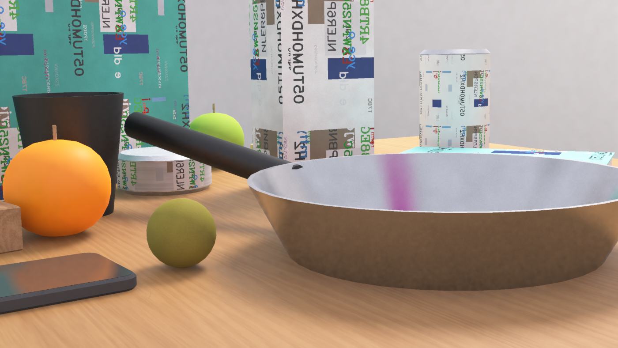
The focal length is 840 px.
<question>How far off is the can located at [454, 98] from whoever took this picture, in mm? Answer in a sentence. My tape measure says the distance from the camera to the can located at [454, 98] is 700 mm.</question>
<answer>Measured from the camera, the can located at [454, 98] is 700 mm away.</answer>
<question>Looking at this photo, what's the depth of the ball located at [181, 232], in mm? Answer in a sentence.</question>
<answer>The distance from the camera to the ball located at [181, 232] is 422 mm.</answer>
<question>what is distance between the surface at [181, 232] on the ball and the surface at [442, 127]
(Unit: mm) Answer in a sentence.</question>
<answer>Between the surface at [181, 232] on the ball and the surface at [442, 127], the distance is 342 mm.</answer>
